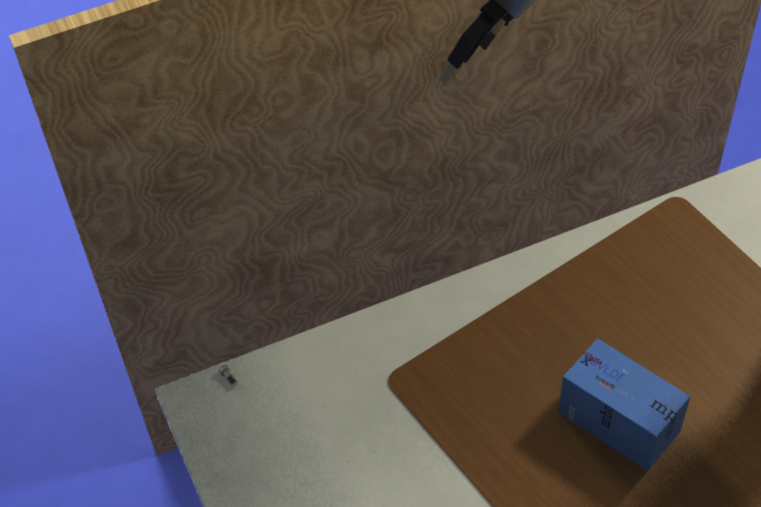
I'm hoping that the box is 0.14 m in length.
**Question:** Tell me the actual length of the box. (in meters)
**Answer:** 0.13

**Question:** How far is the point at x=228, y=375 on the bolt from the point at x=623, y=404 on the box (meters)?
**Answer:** 0.44

